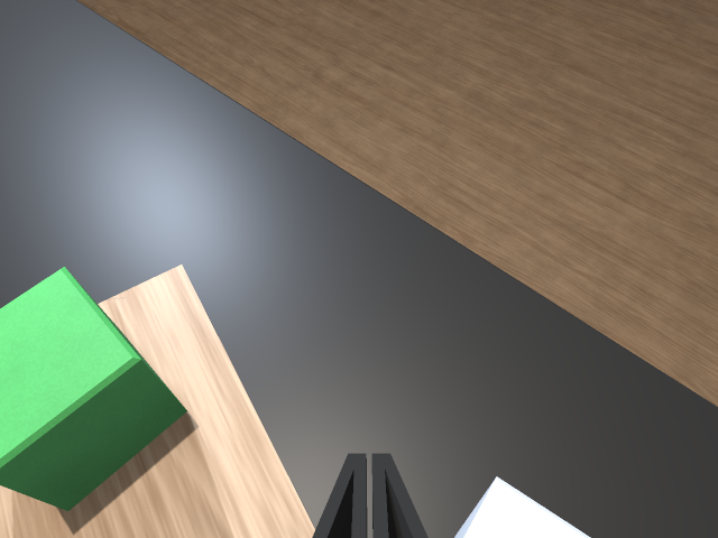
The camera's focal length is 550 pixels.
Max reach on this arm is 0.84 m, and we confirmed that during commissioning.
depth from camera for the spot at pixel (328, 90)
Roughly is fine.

1.62 m.

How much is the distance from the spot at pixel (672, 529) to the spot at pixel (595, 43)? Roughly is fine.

~1.83 m

